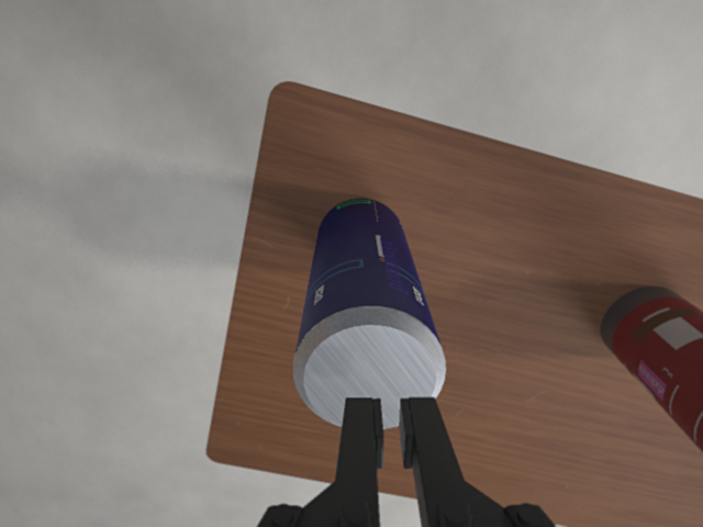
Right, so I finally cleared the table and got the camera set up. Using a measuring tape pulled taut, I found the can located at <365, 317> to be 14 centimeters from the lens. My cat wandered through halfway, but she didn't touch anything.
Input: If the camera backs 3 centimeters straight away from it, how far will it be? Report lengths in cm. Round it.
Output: 17
